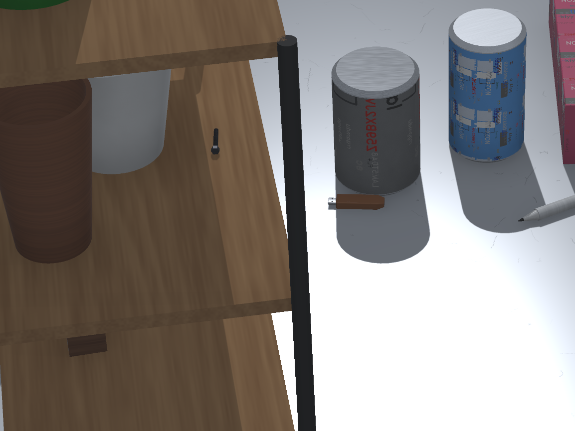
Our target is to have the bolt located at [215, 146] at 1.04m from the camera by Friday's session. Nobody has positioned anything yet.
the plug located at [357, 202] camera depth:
1.98m
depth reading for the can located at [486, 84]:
1.98m
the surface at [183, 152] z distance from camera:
1.45m
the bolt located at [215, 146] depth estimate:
1.45m
